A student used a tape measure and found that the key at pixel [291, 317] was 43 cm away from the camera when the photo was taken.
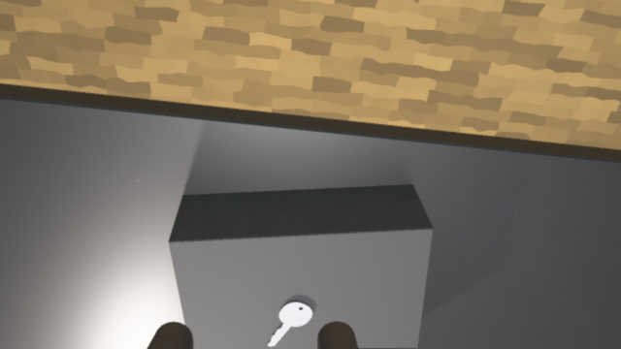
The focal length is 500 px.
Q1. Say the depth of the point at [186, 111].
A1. 41.8 cm.

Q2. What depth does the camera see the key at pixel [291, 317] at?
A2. Depth: 43 cm.

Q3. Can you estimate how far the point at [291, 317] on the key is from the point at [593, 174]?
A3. I get 30.9 cm.

